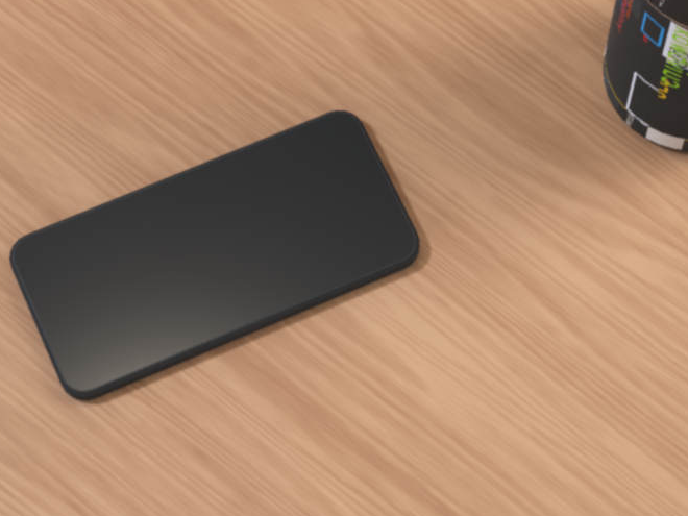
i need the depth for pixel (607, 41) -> 96.3 cm
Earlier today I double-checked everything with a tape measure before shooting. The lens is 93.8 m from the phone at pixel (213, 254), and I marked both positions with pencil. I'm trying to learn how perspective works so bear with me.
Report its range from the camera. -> I think there's been a mix-up: it looks like 93.8 cm, not 93.8 m.
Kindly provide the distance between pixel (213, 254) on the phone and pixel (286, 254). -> 3 cm
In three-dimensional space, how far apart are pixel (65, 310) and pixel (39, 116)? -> 9.3 cm
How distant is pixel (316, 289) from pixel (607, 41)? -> 16.3 cm
